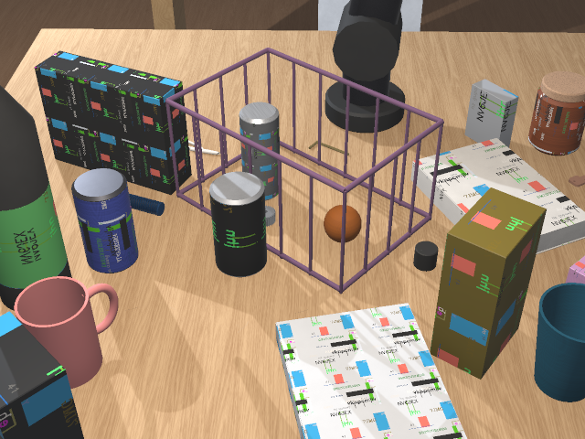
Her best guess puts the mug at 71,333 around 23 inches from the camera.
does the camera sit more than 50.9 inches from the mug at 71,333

no

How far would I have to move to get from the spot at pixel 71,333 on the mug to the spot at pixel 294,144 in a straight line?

about 20 inches

